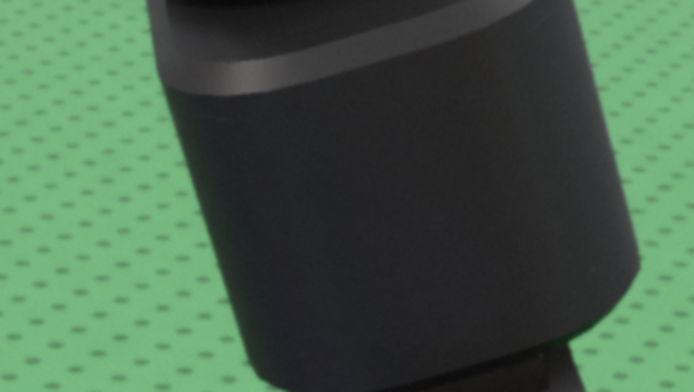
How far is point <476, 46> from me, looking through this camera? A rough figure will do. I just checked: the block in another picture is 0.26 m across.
Its depth is about 0.45 m.
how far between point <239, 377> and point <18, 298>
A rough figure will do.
I get 0.29 m.
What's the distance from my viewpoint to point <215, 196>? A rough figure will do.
It's about 0.46 m away.
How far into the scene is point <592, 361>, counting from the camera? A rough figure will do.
Looks like 3.08 m.
